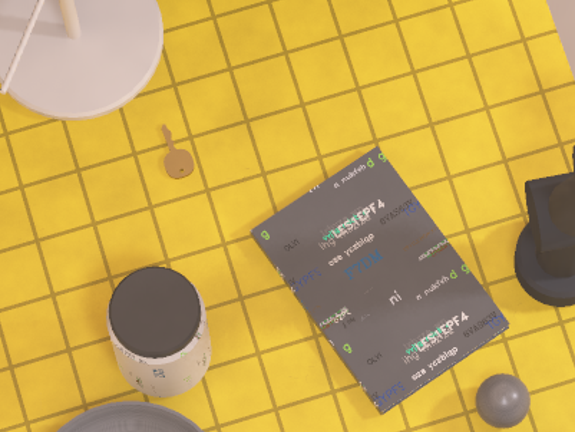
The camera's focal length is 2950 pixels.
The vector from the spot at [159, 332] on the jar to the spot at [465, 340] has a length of 0.28m.
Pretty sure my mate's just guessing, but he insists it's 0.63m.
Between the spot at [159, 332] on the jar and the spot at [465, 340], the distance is 0.28m.
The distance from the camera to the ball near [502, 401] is 2.44m.
